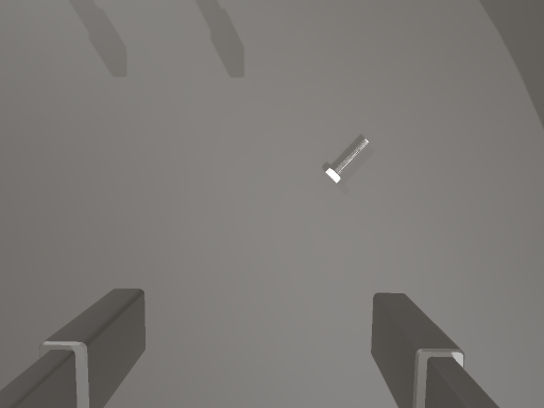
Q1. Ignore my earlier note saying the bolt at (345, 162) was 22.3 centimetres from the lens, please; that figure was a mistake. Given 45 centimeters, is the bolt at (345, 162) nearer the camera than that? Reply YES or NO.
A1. YES

